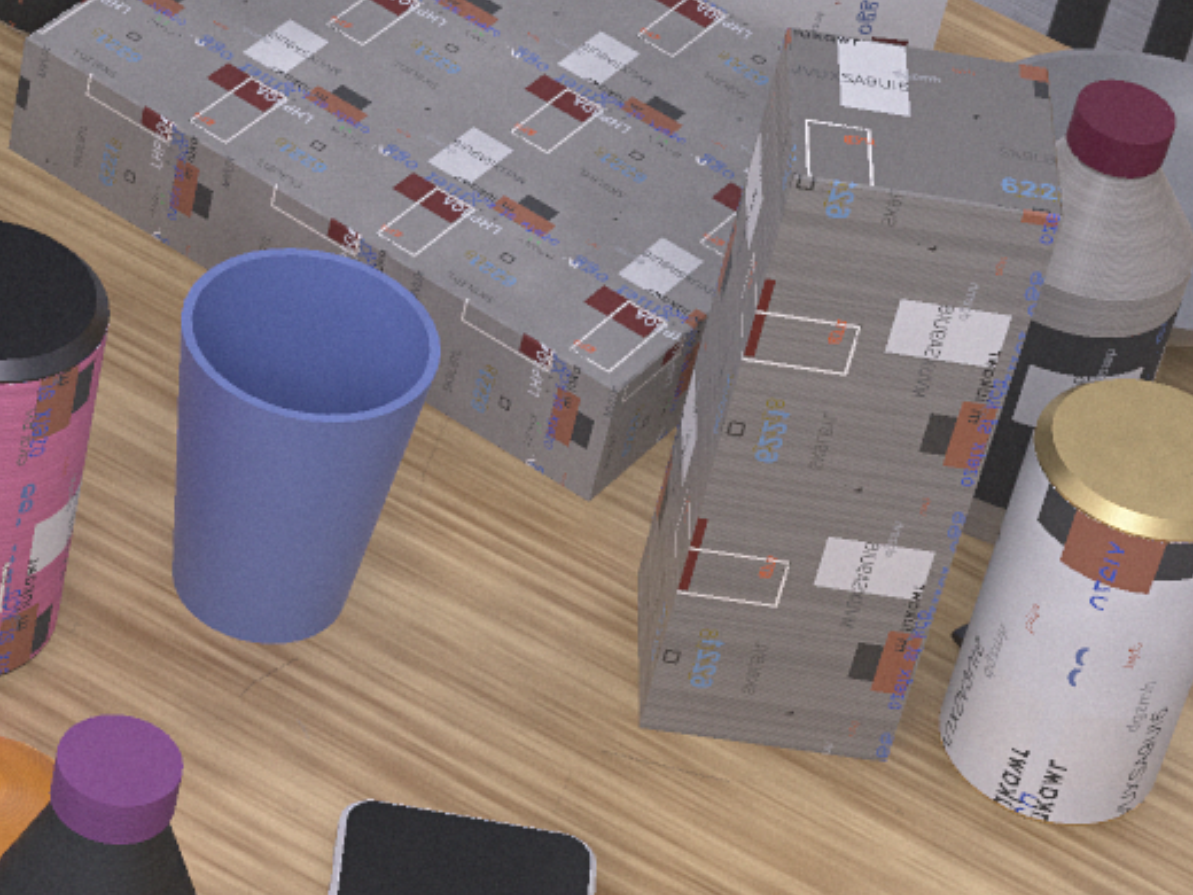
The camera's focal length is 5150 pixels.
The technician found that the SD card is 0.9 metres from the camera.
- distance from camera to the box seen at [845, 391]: 1.4 metres
